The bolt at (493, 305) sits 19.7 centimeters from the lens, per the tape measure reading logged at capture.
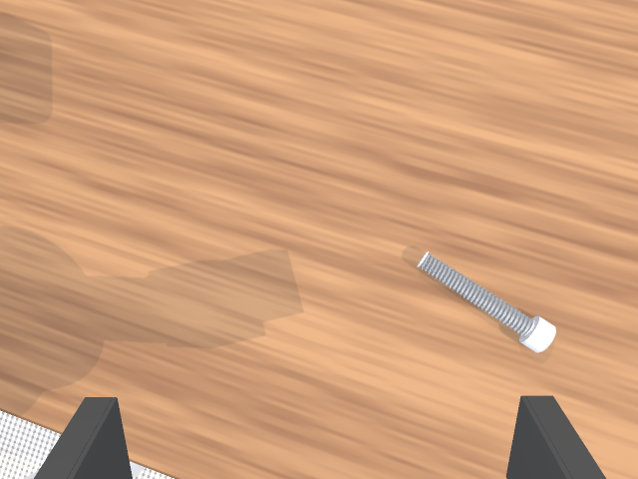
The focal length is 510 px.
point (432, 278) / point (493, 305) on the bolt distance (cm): 2.6
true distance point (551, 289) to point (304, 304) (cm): 10
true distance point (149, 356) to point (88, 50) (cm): 14.3
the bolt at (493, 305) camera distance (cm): 19.7
